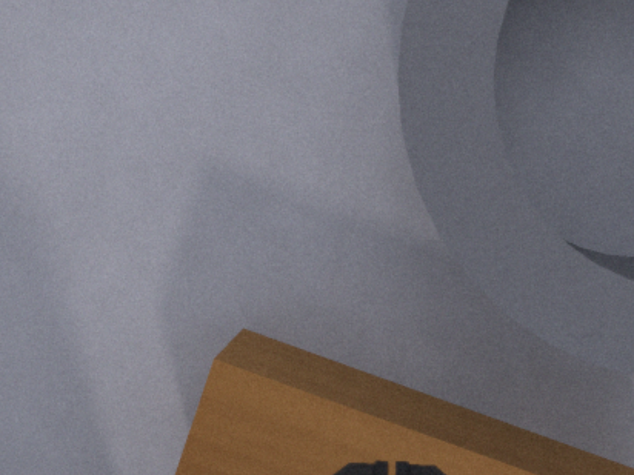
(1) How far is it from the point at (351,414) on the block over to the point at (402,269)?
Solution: Approximately 41 mm.
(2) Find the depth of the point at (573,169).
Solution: Approximately 195 mm.
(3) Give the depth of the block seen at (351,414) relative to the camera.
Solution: Approximately 177 mm.
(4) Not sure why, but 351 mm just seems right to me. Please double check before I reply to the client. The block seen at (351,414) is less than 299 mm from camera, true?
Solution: Yes.
